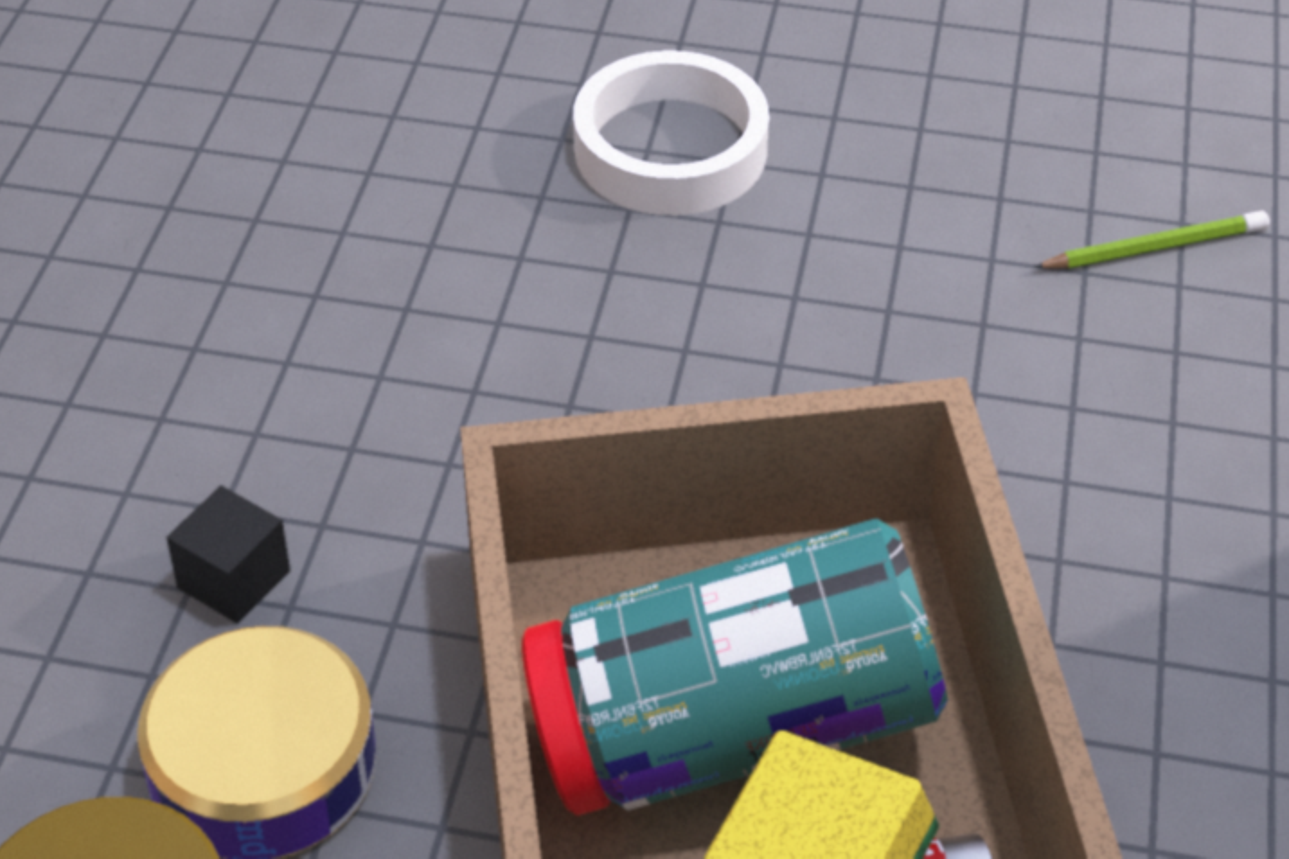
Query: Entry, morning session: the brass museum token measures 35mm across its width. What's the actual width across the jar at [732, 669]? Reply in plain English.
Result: I'd estimate 69mm.
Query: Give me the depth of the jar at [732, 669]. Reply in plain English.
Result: About 812mm.
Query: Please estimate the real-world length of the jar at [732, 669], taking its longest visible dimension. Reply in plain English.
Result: 141mm, roughly.
